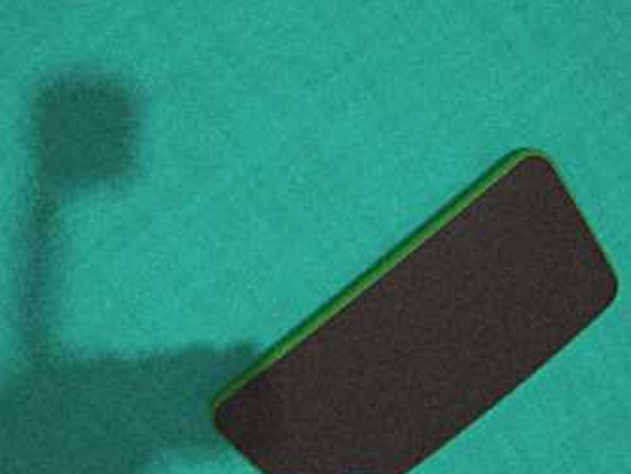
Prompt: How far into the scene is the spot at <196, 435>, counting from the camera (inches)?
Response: 8.1

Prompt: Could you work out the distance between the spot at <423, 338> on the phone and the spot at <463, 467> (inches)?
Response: 2.7

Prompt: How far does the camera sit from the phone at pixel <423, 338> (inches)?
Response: 7.8

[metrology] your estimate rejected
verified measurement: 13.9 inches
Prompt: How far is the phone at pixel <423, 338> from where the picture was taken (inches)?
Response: 13.9

